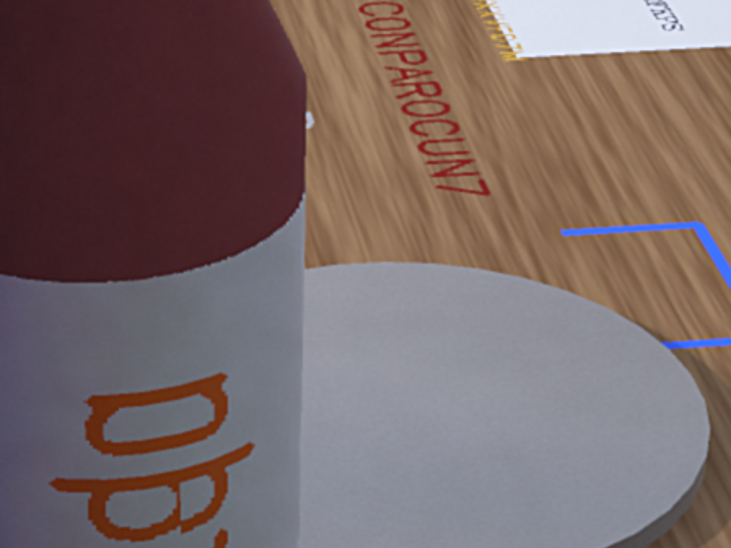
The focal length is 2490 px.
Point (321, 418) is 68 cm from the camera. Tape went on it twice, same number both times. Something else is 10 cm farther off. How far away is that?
78 cm
